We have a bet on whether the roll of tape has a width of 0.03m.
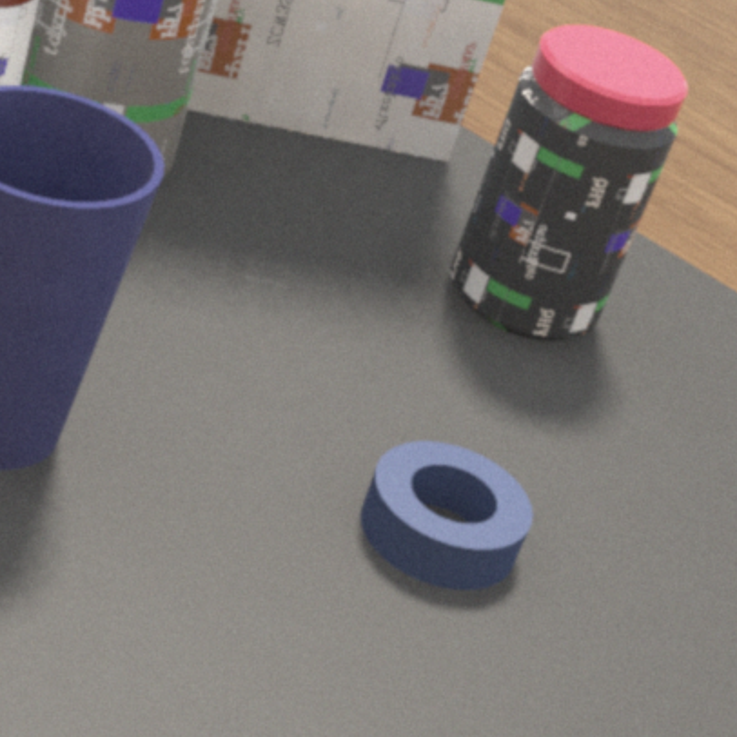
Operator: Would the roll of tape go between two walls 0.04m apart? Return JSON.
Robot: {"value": false}
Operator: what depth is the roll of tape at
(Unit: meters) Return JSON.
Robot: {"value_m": 0.702}
